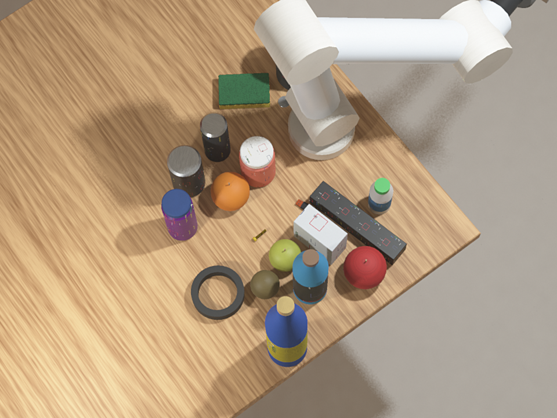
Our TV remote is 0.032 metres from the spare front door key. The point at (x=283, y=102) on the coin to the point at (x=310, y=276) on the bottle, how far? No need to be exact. ~0.4 metres
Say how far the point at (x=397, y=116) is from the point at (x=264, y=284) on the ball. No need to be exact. ~1.3 metres
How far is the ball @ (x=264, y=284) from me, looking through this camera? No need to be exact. ~2.4 metres
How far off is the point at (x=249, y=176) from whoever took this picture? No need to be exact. ~2.5 metres
